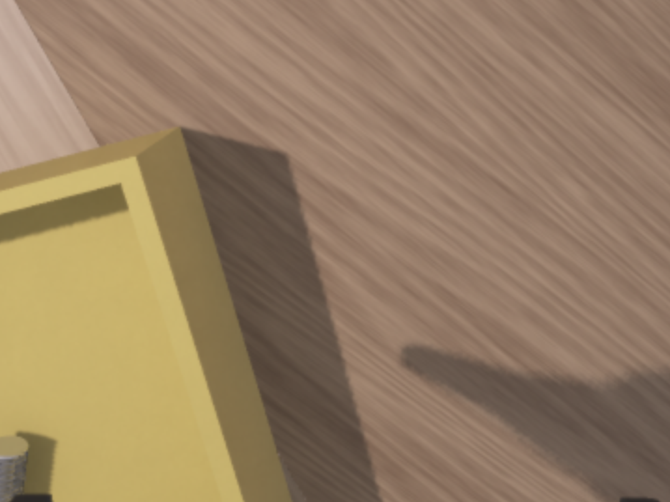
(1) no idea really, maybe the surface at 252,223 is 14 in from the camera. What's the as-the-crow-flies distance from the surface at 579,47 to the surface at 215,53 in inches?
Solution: I get 4.3 in.
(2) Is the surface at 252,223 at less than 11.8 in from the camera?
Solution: Yep.
